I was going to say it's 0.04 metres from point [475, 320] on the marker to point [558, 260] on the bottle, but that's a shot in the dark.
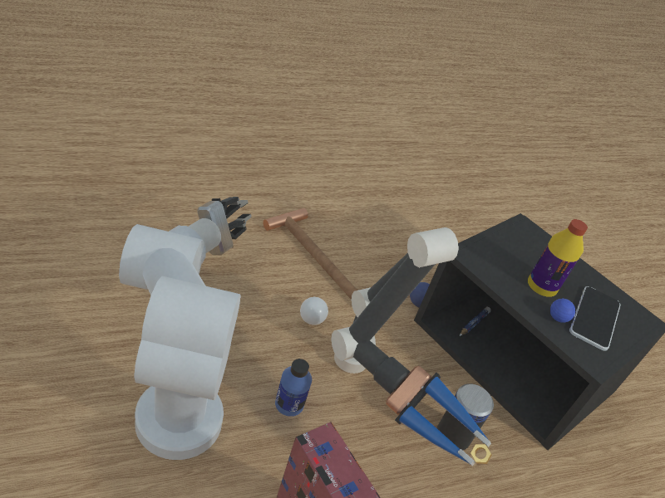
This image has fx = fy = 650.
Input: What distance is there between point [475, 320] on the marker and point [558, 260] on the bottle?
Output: Roughly 0.28 metres.
